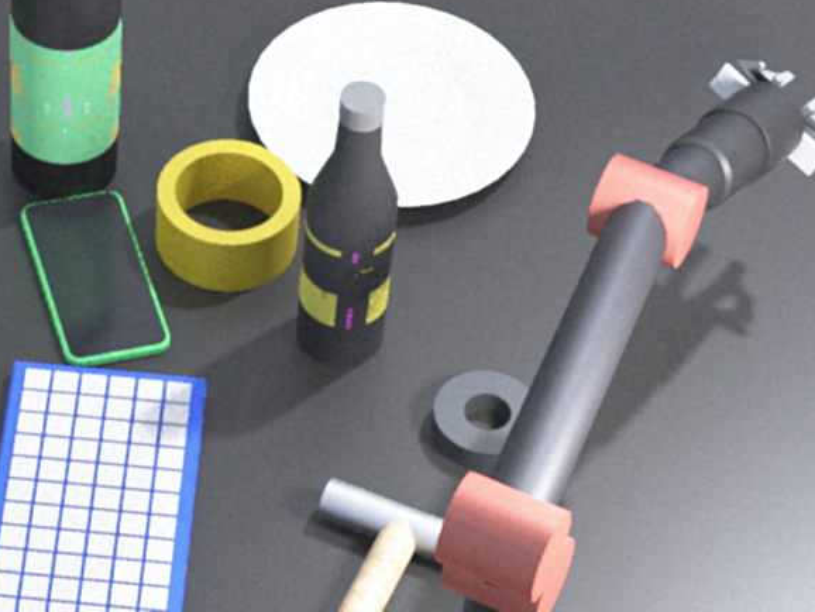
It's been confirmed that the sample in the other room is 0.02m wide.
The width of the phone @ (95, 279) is 0.07m.
